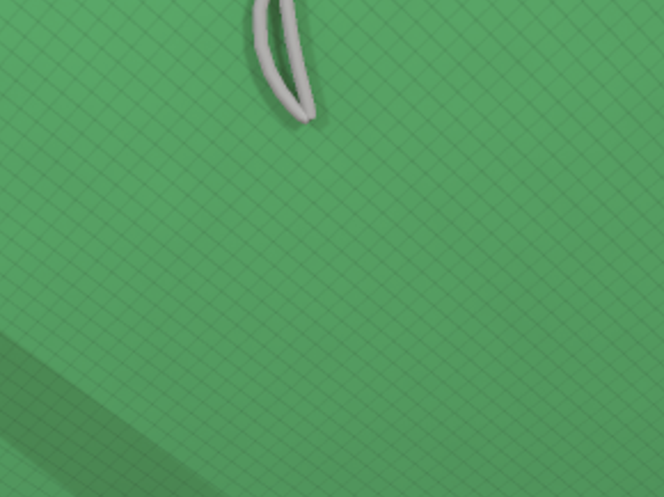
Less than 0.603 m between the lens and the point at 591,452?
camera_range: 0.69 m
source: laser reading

No

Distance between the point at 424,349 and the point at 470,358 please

0.033 m

